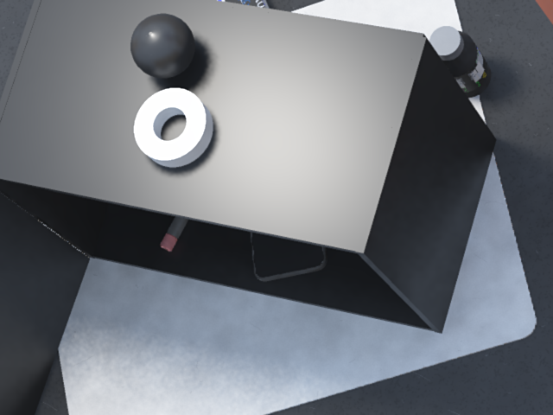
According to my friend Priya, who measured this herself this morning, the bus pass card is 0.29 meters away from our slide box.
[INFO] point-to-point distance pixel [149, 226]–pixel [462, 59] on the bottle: 0.36 meters
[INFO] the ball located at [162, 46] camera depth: 1.9 meters
